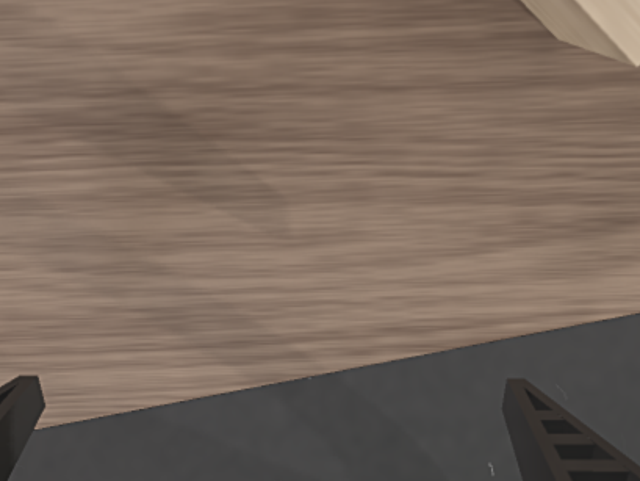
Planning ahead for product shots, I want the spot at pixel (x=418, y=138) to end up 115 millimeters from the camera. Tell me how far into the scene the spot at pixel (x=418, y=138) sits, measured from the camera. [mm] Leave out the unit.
105
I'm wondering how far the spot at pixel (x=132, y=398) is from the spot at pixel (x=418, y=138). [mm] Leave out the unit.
80
